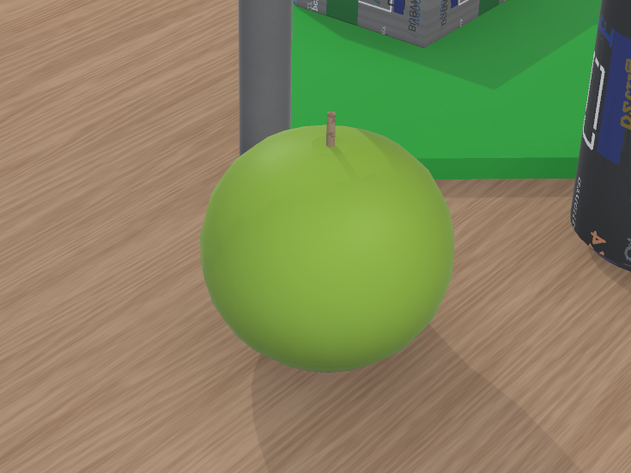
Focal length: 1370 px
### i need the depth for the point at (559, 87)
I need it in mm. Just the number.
566

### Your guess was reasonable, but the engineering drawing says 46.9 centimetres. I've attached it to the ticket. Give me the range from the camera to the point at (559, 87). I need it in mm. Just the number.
469

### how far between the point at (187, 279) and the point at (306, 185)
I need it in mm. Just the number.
76

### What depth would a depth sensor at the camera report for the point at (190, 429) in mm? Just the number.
328

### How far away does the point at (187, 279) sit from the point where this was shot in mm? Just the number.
381

